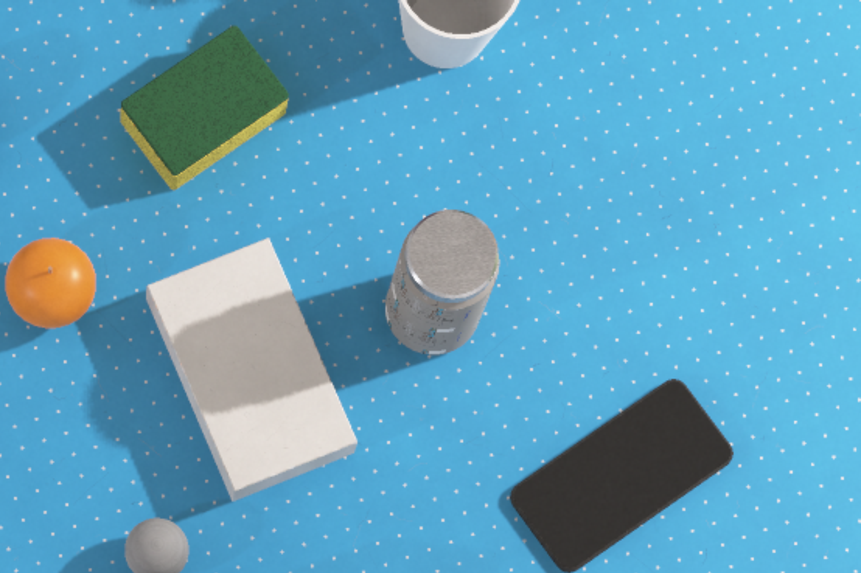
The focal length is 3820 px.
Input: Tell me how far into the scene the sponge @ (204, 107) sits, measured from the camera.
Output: 2.6 m
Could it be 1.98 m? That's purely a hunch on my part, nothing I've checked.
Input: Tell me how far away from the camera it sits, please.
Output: 2.6 m
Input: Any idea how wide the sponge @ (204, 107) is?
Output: 0.07 m
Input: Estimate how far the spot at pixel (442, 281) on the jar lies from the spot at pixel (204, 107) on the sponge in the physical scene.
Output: 0.24 m
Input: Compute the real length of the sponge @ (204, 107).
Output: 0.1 m
